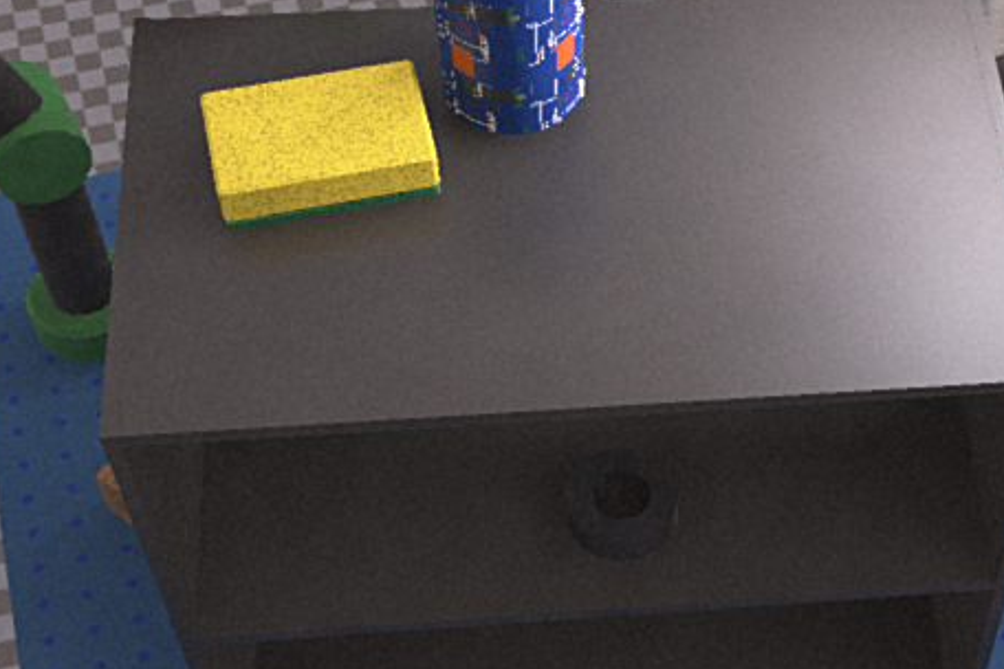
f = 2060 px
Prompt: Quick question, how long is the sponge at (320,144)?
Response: My estimate is 106mm.

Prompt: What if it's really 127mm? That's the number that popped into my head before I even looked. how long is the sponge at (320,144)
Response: Roughly 106mm.

